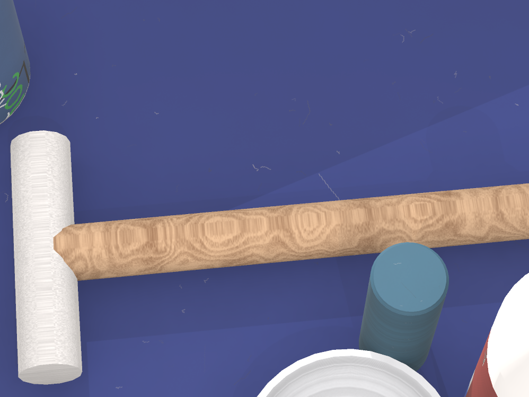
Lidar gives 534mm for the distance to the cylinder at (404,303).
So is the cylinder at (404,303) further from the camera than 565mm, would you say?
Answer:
no
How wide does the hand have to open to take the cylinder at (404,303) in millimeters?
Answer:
27mm
